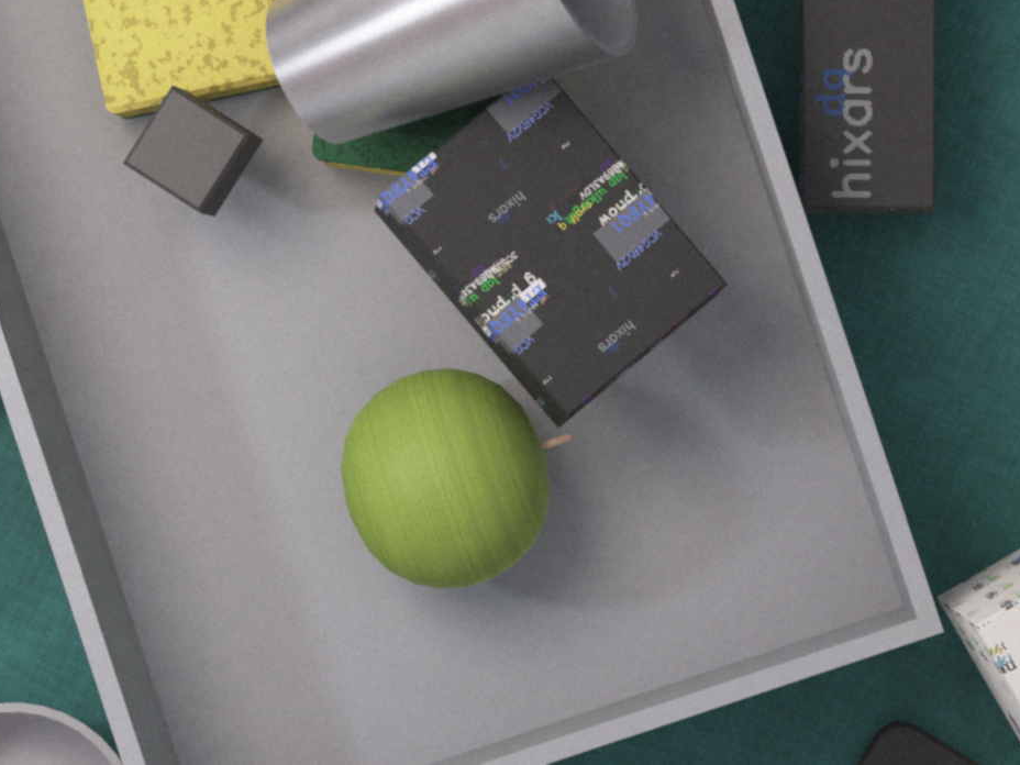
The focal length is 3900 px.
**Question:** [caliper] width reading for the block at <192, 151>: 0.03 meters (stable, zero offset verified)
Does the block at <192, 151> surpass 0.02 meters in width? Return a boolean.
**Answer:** true

